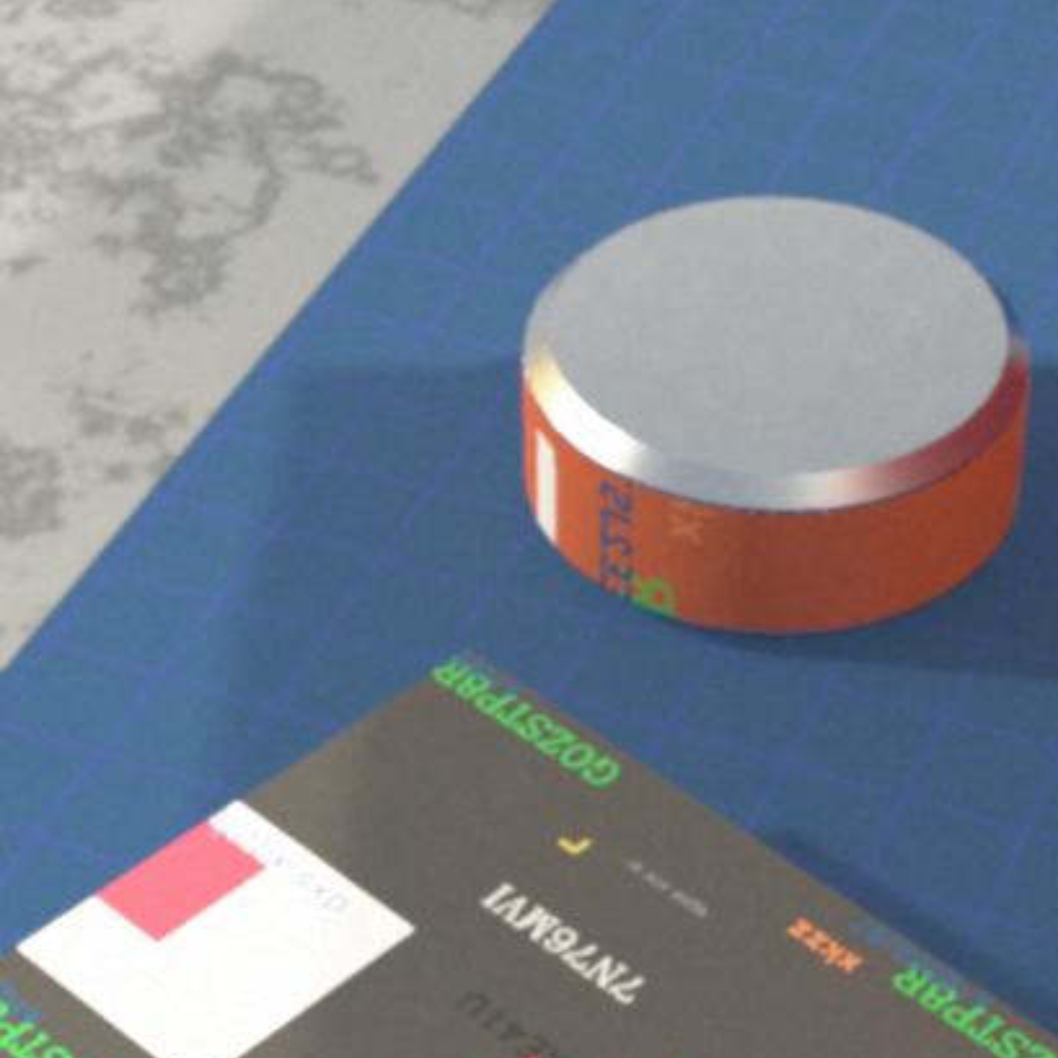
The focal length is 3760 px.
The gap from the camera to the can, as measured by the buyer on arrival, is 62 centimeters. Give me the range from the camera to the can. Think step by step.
Distance ≈ 62.0 cm (as stated)
Answer: 62.0 cm
